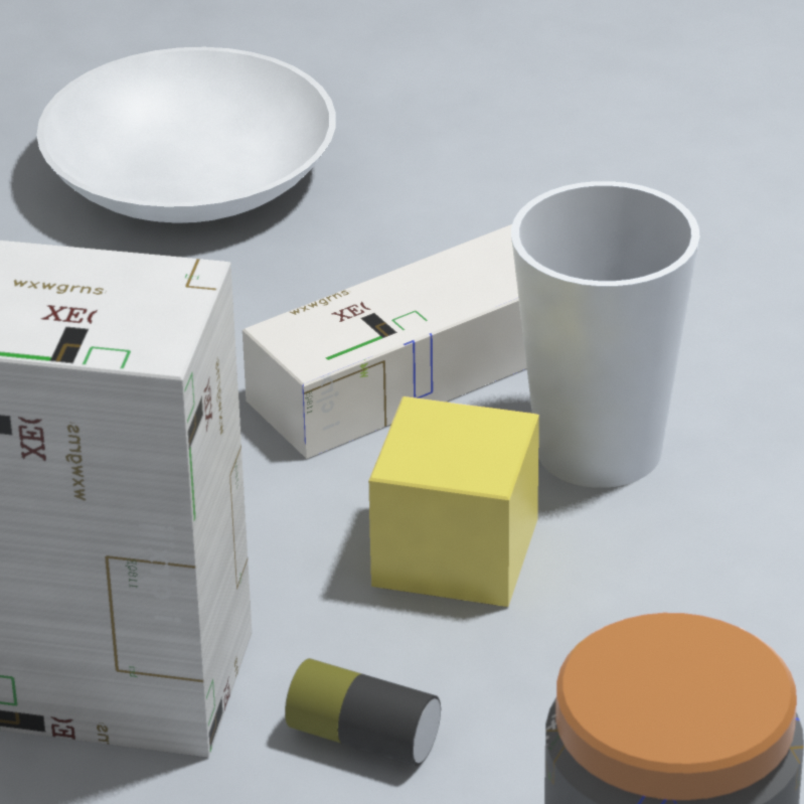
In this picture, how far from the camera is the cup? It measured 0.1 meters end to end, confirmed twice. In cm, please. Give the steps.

Real size = 10.0 cm (your figure)
Endpoints: (562, 479), (614, 183)
Size in the image = sqrt((614 - 562)^2 + (479 - 183)^2) = 301 px
Focal length: about 3210 px
Depth = focal length * real size / size in the image = 3210 * 10.0 / 301 = 106.6 cm
